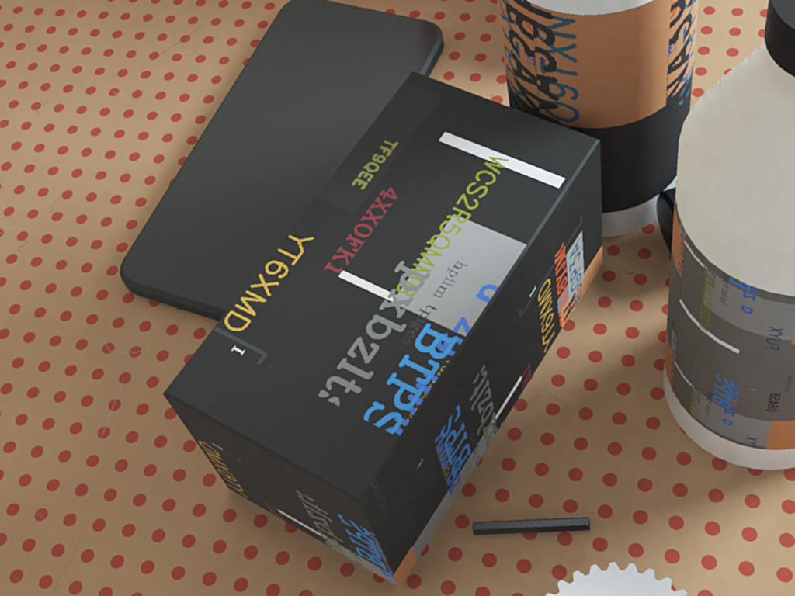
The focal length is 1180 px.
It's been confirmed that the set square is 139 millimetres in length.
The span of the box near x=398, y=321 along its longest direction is 153 millimetres.
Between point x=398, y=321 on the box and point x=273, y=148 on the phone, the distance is 151 millimetres.
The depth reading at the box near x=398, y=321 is 343 millimetres.
